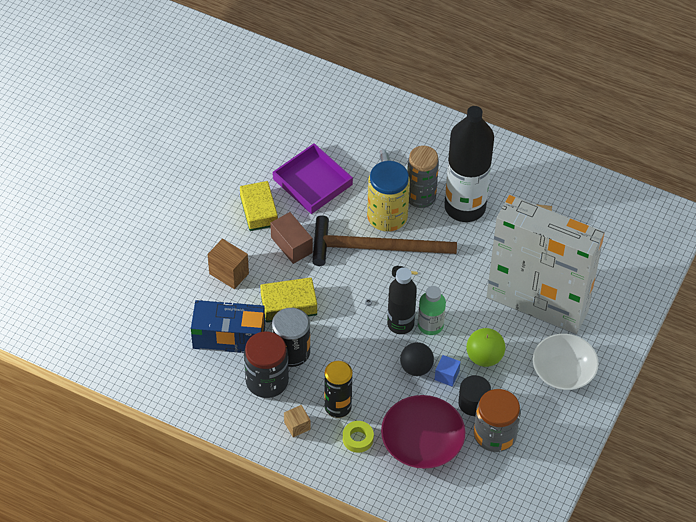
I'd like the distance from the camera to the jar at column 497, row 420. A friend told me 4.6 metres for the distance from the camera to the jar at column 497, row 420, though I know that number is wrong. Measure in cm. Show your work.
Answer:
Actual span ≈ 12.6 cm
Edges: (493, 451), (501, 389)
Apparent span = √((501 − 493)² + (451 − 389)²) = 63 px
Focal length ≈ 1930 px
Depth = focal length × actual span / apparent span = 1930 × 12.6 / 63 = 386.0 cm
